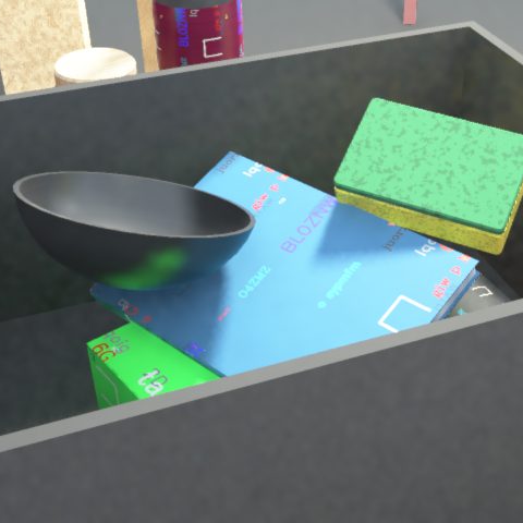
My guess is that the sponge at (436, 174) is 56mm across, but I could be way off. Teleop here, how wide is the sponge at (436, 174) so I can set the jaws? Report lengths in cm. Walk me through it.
Depth: about 53.9 cm
Endpoints: (416, 229), (449, 117)
Size in pixels = sqrt((449 - 416)^2 + (229 - 117)^2) = 117 px
Focal length: about 910 px
Physical size = depth * size in pixels / focal length = 53.9 * 117 / 910 = 6.9 cm
